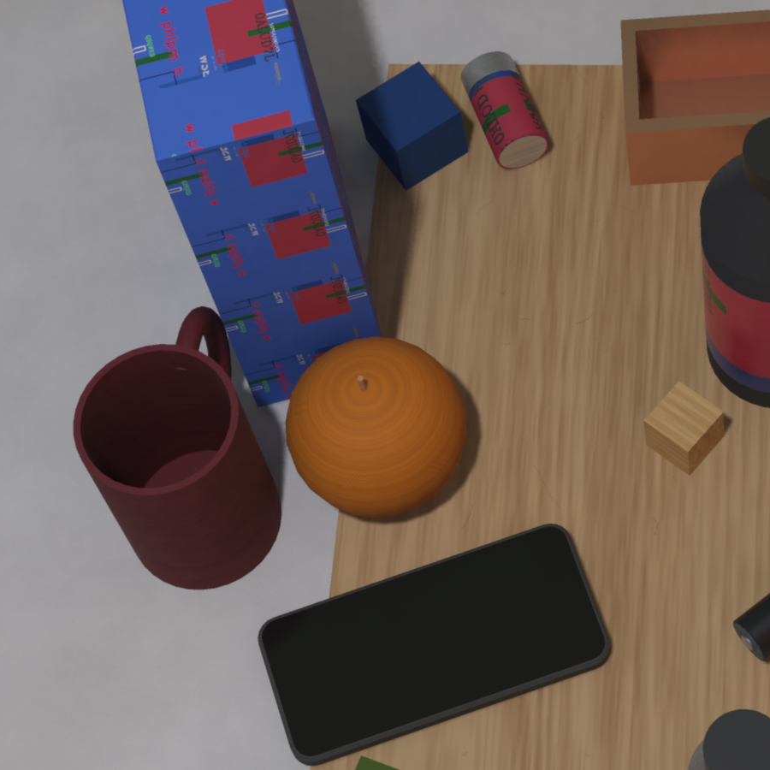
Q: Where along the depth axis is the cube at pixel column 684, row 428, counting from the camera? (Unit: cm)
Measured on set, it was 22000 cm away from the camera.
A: 22000 cm can't be right. It looks like about 106 cm.
